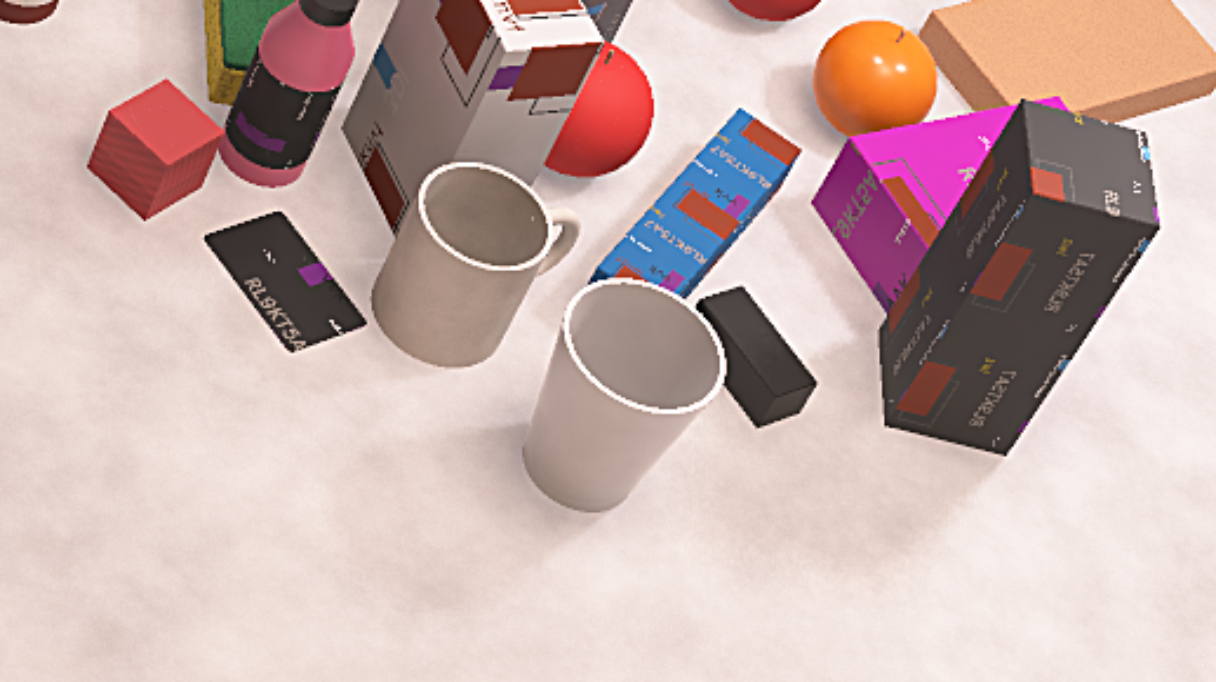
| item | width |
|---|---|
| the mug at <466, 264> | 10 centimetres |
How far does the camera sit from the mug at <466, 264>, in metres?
2.71 m
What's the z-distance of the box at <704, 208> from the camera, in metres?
2.93 m
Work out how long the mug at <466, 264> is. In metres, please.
0.15 m
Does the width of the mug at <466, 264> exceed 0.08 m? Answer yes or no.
Yes
